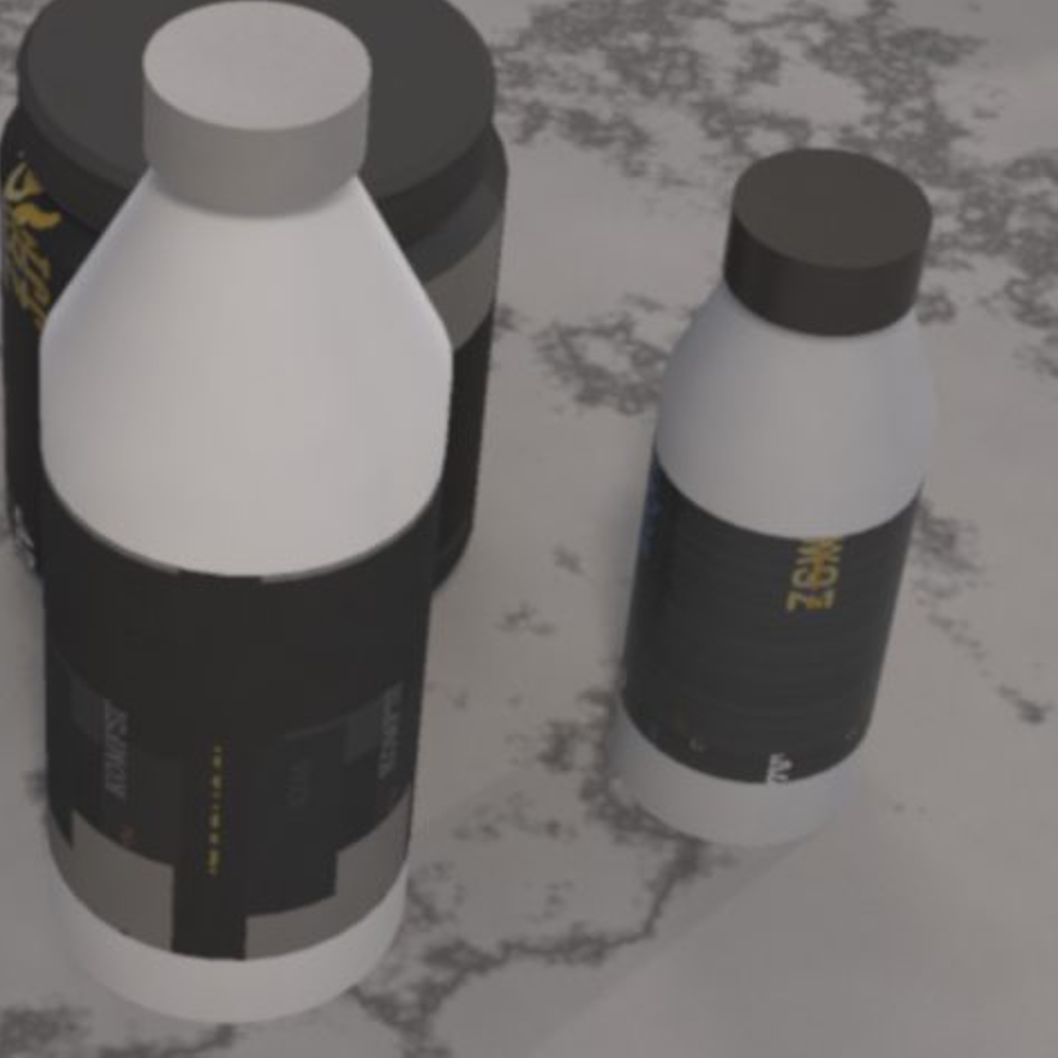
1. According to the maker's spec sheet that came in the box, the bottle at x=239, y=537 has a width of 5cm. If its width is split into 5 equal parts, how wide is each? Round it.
1cm.
